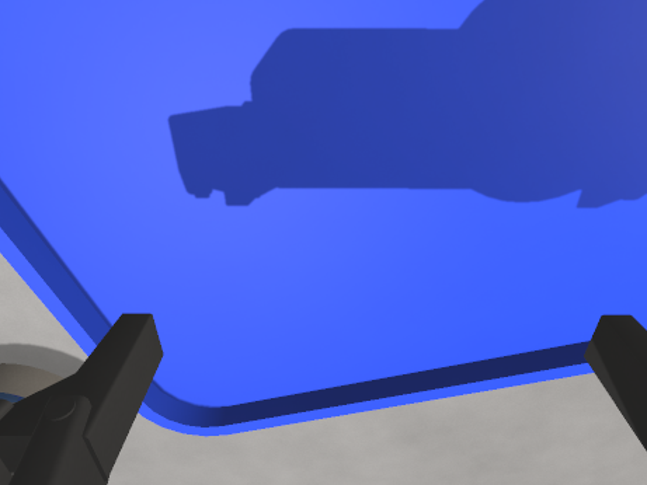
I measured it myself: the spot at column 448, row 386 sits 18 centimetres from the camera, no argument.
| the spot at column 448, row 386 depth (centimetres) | 18 |
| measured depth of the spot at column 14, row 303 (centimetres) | 17.8 |
